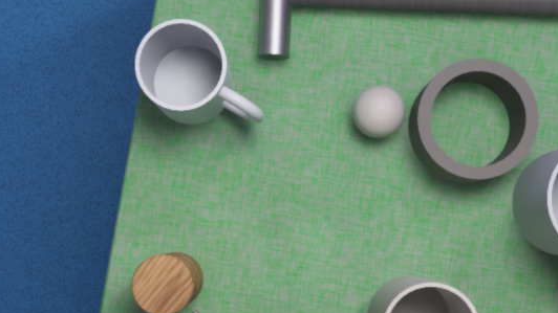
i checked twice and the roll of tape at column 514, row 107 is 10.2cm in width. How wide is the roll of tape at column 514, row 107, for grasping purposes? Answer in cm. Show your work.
Actual size = 10.2 cm (as stated)
There's nothing to calculate: the width is 10.2 cm.
